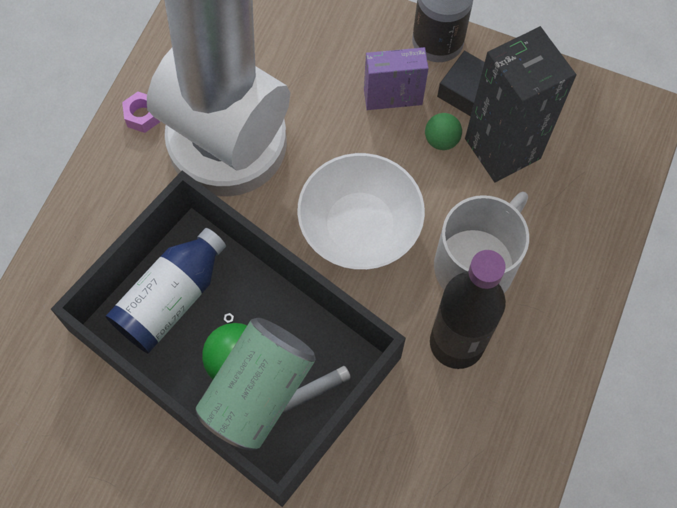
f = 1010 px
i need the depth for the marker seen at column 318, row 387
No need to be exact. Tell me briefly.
Around 105 centimeters.
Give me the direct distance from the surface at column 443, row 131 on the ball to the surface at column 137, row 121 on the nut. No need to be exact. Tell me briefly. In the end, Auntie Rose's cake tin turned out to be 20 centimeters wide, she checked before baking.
Around 35 centimeters, point to point.
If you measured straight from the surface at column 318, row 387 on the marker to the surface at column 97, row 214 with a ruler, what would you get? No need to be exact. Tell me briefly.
33 centimeters
